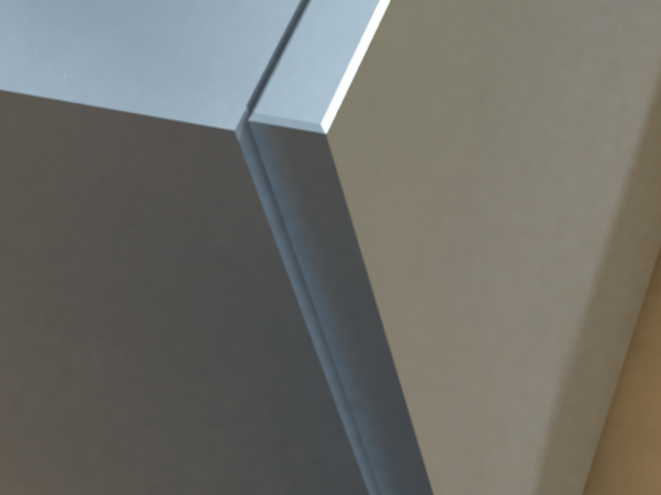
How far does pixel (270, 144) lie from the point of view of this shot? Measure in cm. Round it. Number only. 26
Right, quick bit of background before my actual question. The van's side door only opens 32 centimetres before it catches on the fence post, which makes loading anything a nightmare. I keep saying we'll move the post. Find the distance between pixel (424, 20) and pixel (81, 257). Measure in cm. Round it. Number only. 8
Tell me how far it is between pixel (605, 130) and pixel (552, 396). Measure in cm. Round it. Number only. 8
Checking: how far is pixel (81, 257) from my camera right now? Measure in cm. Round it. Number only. 31
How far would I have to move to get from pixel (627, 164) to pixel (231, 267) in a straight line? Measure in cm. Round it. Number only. 23
